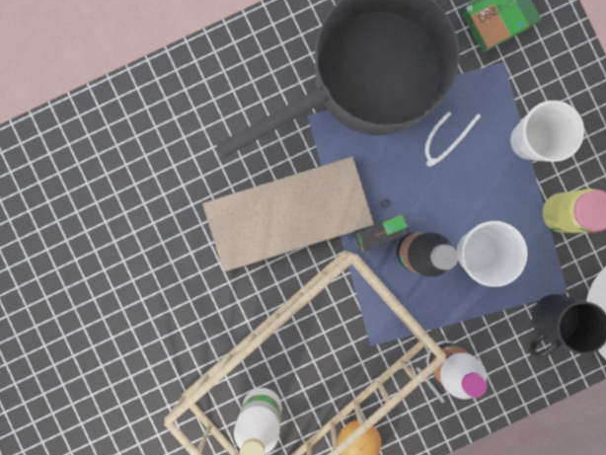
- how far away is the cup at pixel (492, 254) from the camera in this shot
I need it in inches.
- ~44 inches
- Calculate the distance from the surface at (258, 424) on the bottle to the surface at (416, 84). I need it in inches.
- ~21.9 inches
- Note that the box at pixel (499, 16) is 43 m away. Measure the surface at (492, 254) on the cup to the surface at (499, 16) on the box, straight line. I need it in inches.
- ~14.1 inches
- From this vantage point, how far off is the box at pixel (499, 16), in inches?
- It looks closer to 43.1 inches, so I'd double-check that 43 m.
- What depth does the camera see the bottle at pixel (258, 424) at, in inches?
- ~37.4 inches
